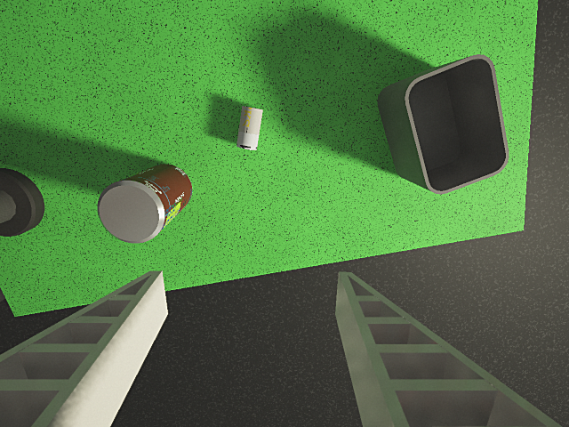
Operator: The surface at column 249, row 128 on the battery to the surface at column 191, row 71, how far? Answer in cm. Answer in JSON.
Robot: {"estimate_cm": 10.1}
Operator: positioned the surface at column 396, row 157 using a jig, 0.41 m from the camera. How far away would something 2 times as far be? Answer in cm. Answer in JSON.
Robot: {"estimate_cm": 82}
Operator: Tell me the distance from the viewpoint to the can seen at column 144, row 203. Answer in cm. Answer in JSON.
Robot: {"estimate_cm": 31.1}
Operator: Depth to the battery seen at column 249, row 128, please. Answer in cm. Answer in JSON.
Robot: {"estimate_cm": 38.7}
